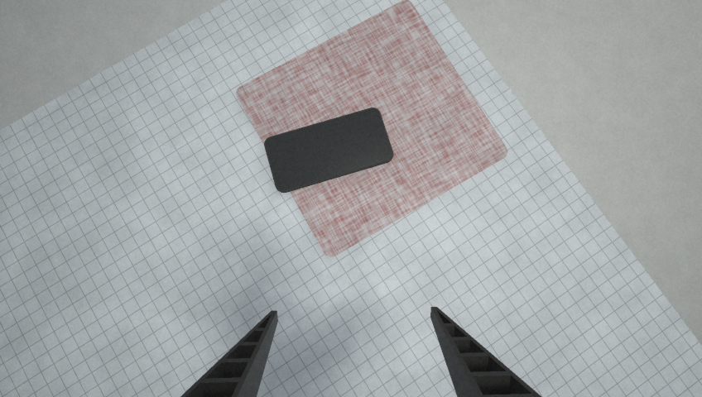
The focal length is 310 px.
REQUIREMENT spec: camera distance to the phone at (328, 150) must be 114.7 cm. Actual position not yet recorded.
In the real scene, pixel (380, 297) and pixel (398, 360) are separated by 7.6 cm, point to point.
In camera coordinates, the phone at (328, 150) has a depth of 39.2 cm.
